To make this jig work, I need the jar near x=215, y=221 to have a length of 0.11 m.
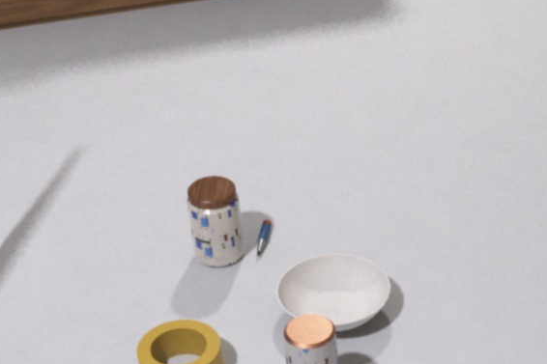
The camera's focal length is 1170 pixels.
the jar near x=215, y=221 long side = 0.14 m.
